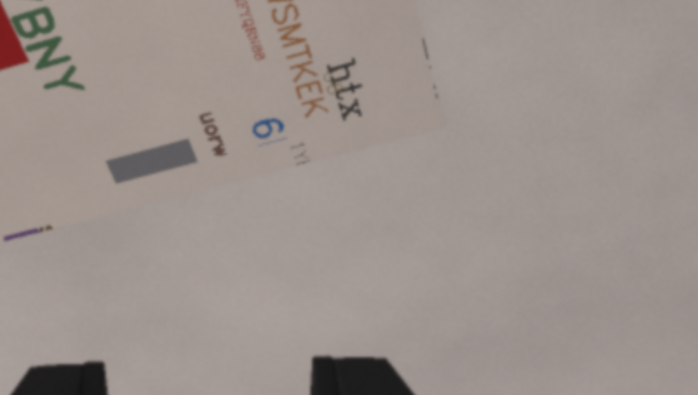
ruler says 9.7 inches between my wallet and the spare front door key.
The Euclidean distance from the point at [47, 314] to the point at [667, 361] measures 5.9 inches.
